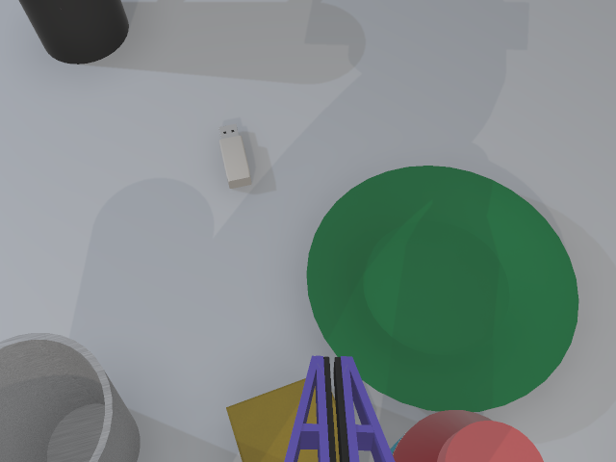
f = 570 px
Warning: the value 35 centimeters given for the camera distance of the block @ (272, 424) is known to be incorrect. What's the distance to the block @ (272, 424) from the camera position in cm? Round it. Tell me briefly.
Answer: Somewhere near 27 centimeters.
